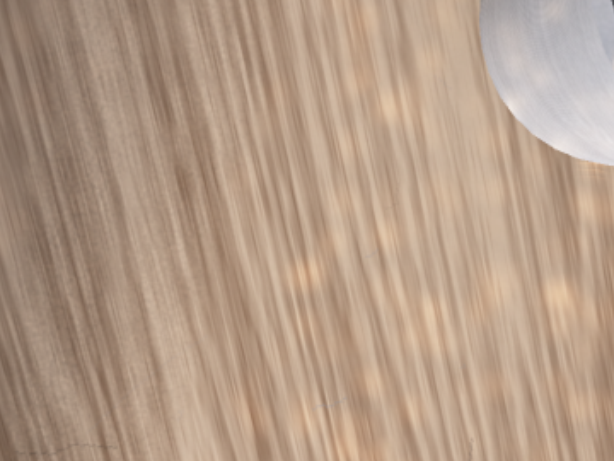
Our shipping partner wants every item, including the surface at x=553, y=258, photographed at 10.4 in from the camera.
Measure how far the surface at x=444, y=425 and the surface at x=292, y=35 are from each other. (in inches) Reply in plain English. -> The vector from the surface at x=444, y=425 to the surface at x=292, y=35 has a length of 4.4 in.
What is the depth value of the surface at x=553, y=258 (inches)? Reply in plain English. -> The range from the camera to the surface at x=553, y=258 is 9.4 in.
